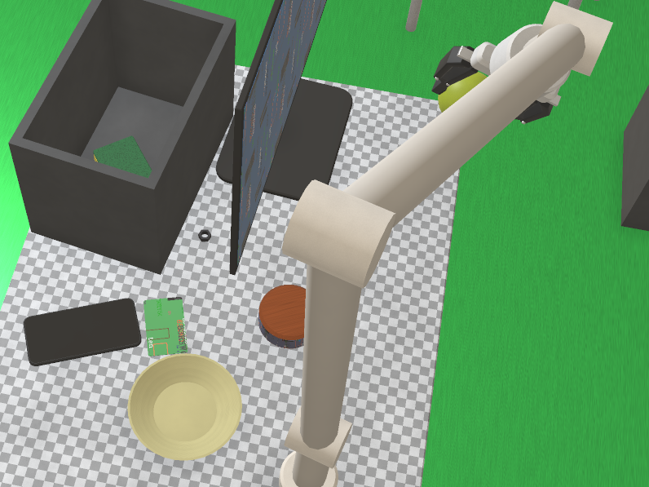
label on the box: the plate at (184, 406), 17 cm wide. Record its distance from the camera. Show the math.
Actual size ≈ 17.0 cm (as stated)
Edges: (145, 446), (223, 367)
Apparent size = sqrt((223 - 145)^2 + (446 - 367)^2) = 111 px
Focal length ≈ 1130 px
Depth = focal length * actual size / apparent size = 1130 * 17.0 / 111 = 173.1 cm
